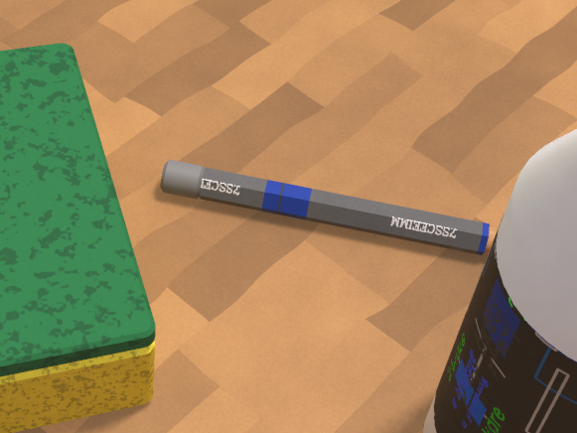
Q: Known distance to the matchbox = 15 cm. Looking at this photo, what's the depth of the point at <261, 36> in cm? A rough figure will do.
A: 38 cm
